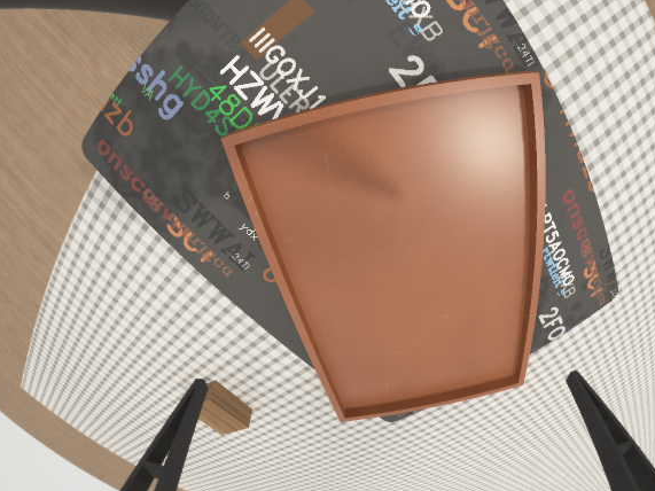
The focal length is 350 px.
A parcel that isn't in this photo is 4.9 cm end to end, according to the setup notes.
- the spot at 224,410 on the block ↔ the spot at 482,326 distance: 19.5 cm
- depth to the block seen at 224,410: 23.7 cm
